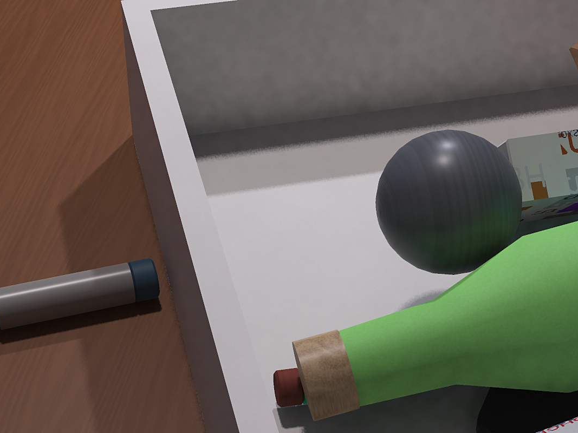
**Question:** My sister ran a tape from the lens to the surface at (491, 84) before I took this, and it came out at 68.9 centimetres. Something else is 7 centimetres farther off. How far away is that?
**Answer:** 75.9 centimetres

